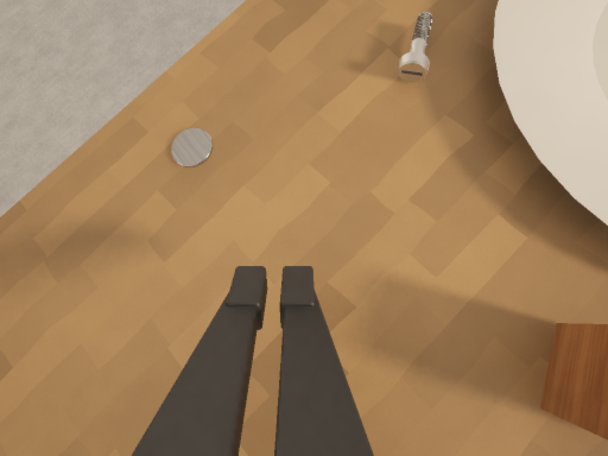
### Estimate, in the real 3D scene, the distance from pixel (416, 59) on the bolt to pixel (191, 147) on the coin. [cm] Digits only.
12.3

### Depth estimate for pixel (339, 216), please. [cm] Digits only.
16.2

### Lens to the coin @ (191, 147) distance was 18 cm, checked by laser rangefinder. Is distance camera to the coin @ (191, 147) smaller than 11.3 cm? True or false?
false

